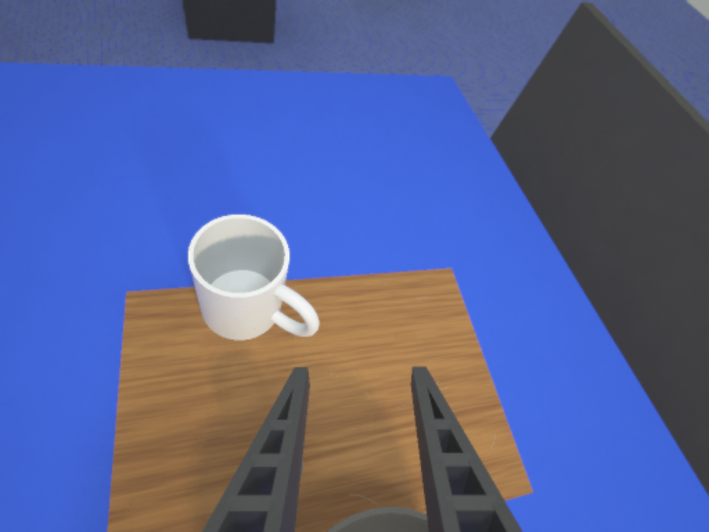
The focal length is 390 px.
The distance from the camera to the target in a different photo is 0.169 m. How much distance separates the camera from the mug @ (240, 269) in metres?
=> 0.337
